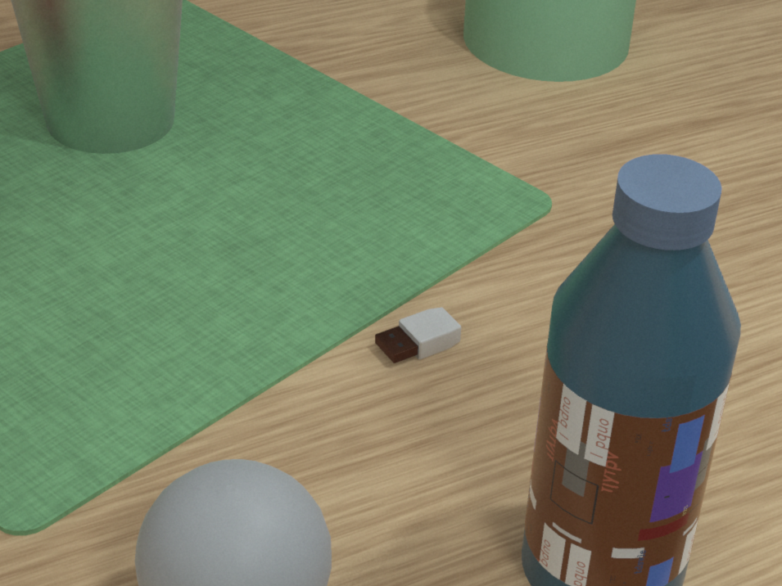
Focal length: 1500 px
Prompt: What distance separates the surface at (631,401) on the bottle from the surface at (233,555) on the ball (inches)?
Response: ~5 in.

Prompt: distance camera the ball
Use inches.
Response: ~17.7 in.

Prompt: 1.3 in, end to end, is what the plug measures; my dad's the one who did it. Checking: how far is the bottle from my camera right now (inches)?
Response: ~17.4 in.

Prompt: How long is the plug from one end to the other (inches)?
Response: 1.3 in.

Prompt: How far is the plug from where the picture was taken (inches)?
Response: ~23.6 in.

